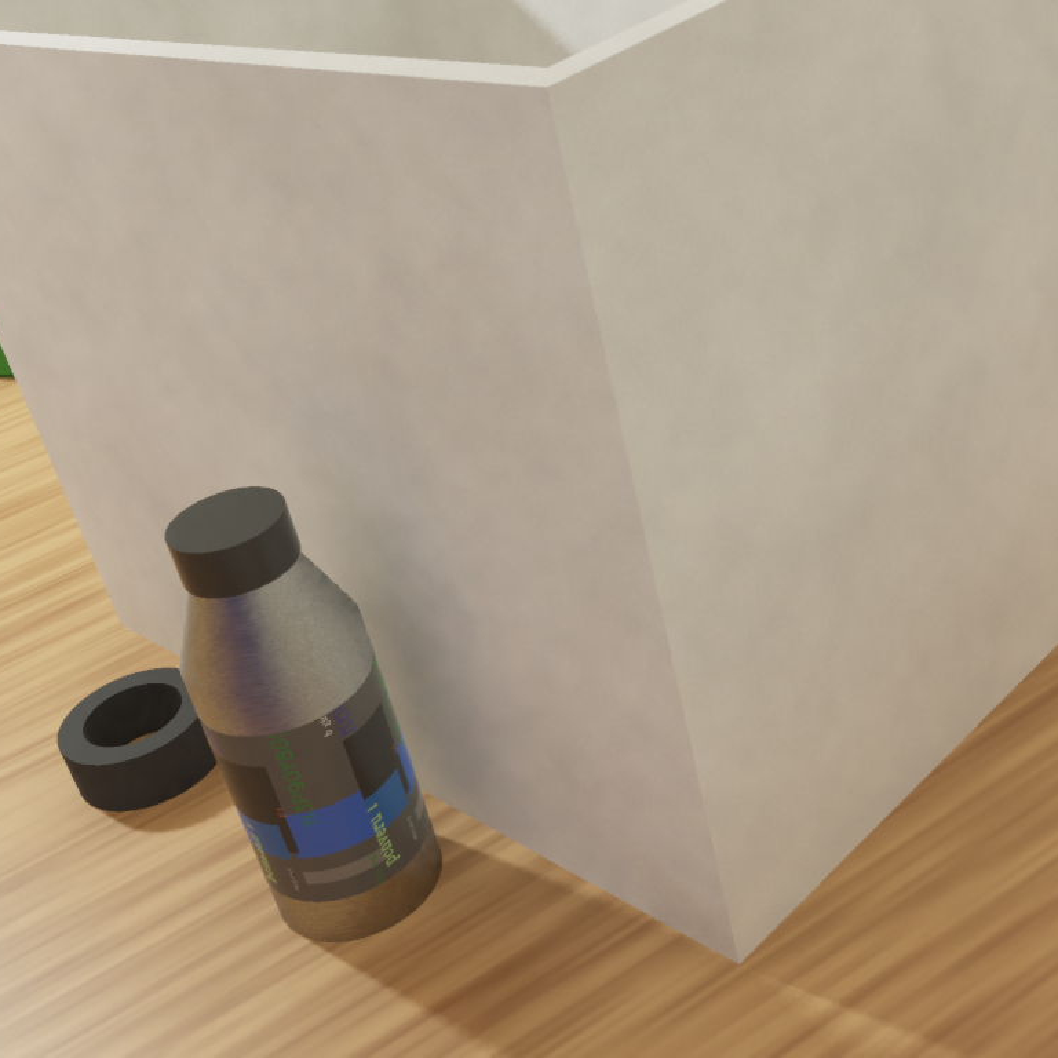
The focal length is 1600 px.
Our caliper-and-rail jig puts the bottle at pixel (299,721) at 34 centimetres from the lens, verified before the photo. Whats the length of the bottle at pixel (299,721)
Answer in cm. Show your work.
Depth = 34.0 cm (your figure)
Edges: (217, 493), (373, 933)
Apparent size = √((373 - 217)² + (933 - 493)²) = 467 px
Actual size = depth × apparent size / focal length = 34.0 × 467 / 1600 = 9.9 cm
